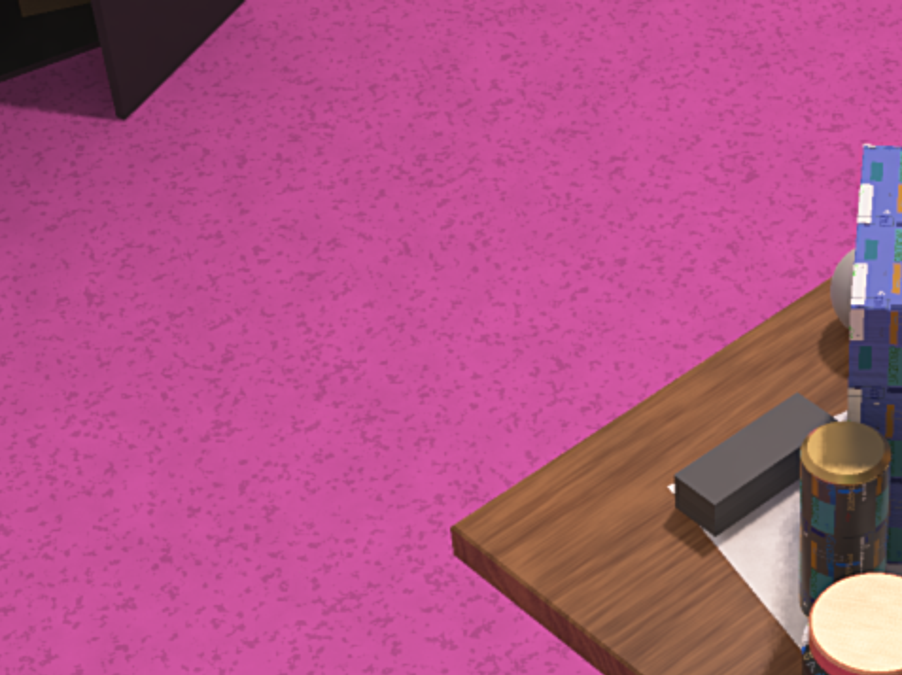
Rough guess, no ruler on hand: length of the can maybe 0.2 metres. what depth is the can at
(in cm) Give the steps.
Physical size ≈ 9.5 cm
Edges: (843, 578), (845, 423)
Size in the image = sqrt((845 - 843)^2 + (578 - 423)^2) = 155 px
Focal length ≈ 2560 px
Distance from the camera = focal length * physical size / size in the image = 2560 * 9.5 / 155 = 156.9 cm
